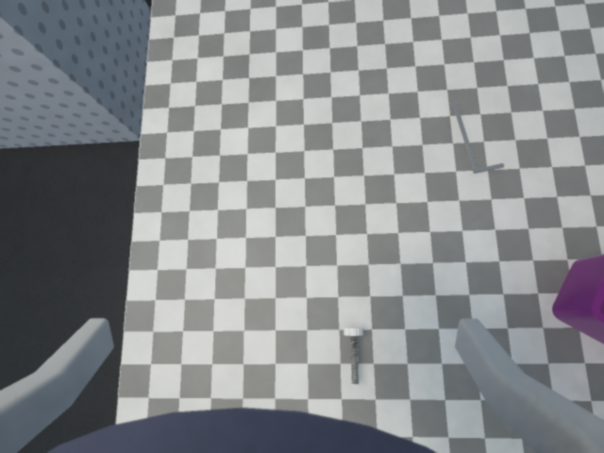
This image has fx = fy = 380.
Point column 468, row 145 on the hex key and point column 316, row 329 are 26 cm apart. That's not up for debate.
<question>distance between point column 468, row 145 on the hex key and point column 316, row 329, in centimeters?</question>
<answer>26 cm</answer>
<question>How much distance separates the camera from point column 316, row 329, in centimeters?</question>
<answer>40 cm</answer>
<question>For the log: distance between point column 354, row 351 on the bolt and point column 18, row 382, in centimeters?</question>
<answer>32.4 cm</answer>
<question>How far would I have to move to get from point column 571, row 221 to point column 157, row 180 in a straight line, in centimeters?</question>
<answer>45.8 cm</answer>
